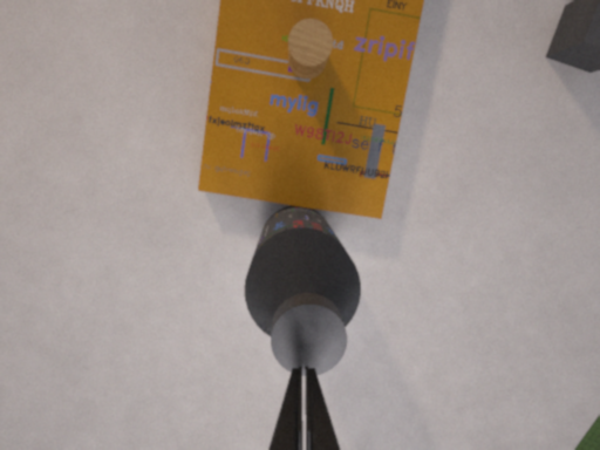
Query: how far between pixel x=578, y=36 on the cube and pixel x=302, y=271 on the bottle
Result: Around 28.4 cm.
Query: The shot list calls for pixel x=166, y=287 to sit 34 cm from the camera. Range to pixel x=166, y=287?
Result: It's about 34.1 cm away.
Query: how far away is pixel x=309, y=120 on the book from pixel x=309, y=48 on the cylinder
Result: They're about 5.9 cm apart.
